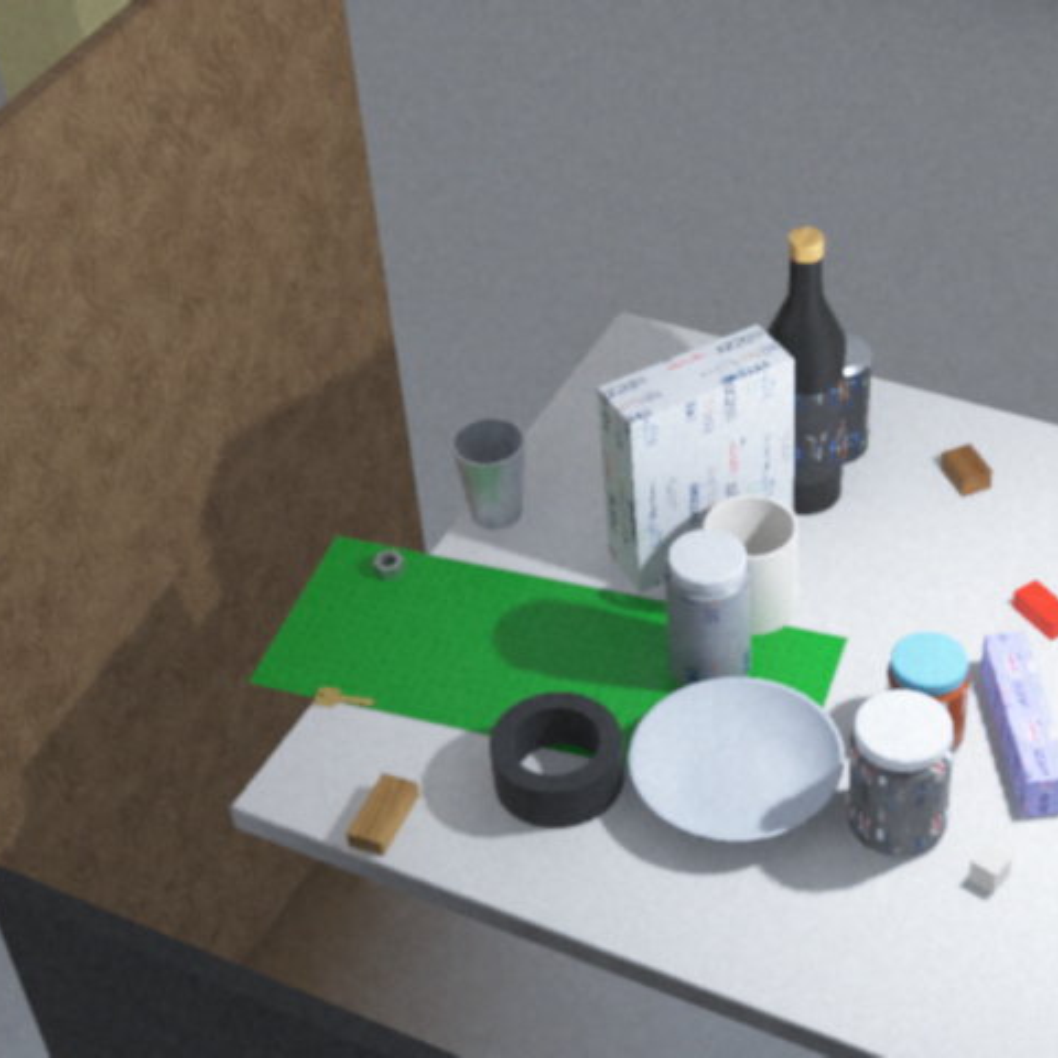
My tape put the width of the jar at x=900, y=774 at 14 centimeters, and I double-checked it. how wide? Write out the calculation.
Real size ≈ 14.0 cm (your figure)
Answer: 14.0 cm
